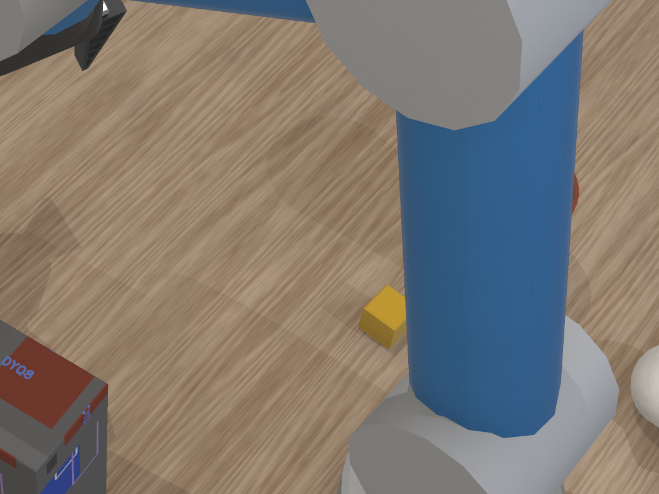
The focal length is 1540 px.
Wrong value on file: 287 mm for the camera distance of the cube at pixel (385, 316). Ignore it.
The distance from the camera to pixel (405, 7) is 610 mm.
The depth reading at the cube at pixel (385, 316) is 1031 mm.
